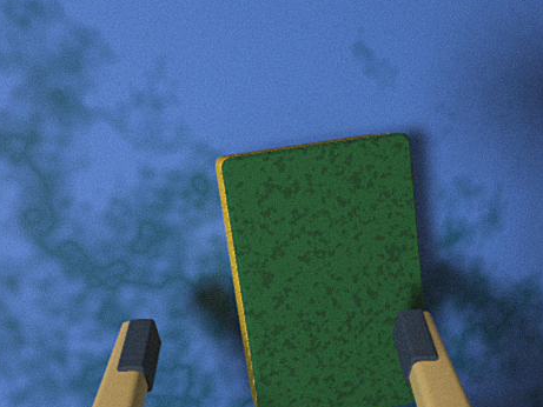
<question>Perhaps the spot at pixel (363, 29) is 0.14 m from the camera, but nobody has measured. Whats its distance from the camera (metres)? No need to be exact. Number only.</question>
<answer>0.17</answer>
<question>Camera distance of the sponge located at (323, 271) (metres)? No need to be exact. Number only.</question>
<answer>0.14</answer>
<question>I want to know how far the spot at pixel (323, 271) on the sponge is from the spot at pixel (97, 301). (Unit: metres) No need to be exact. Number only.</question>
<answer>0.08</answer>
